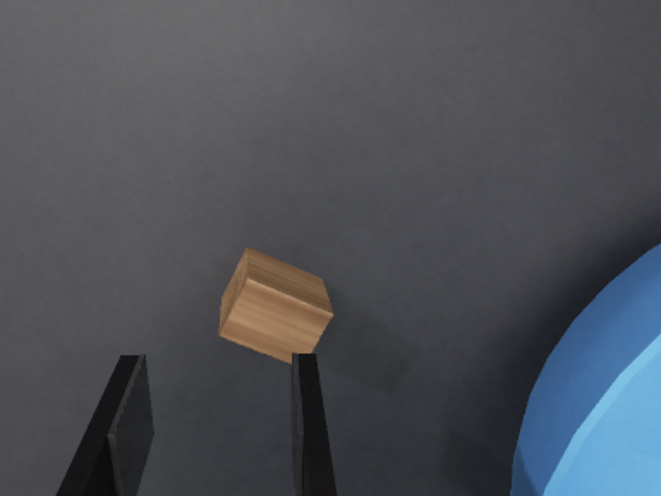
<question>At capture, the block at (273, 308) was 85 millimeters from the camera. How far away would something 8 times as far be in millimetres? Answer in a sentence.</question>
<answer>That comes to 680 mm.</answer>
